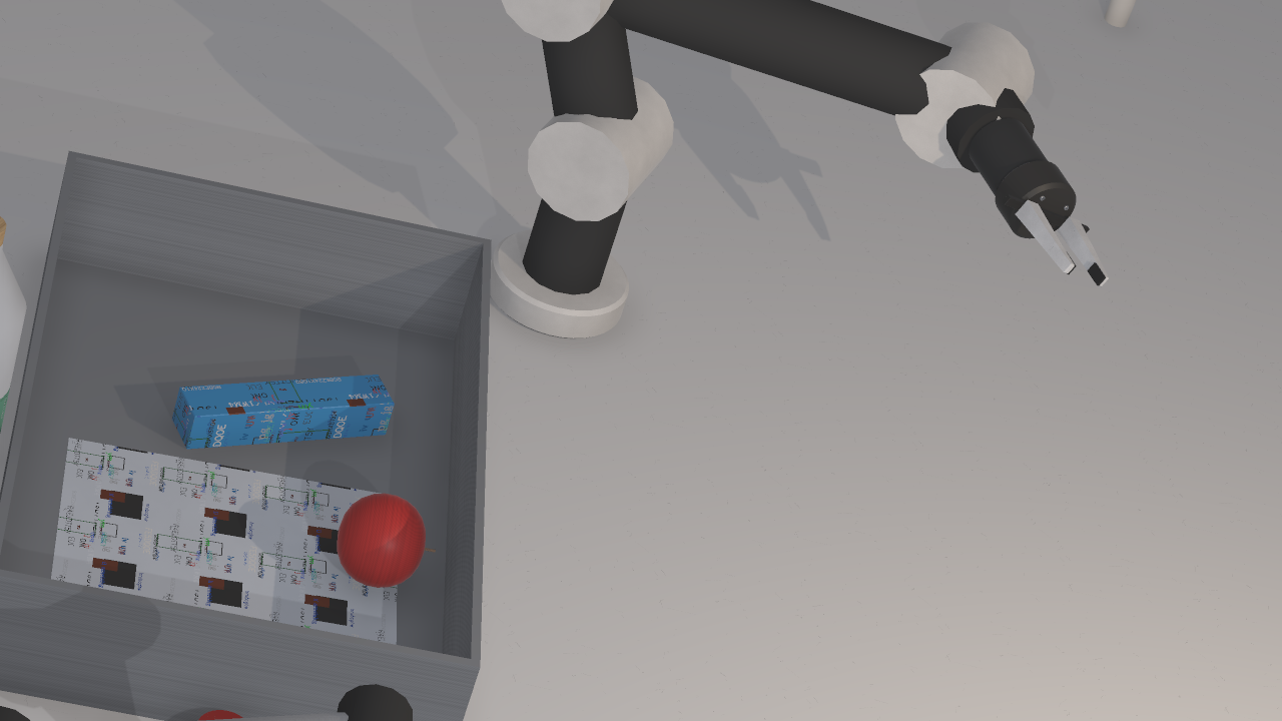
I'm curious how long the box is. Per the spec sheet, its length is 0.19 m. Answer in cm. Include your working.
Real size ~ 19.0 cm (from the question)
There's nothing to calculate: the length is 19.0 cm.
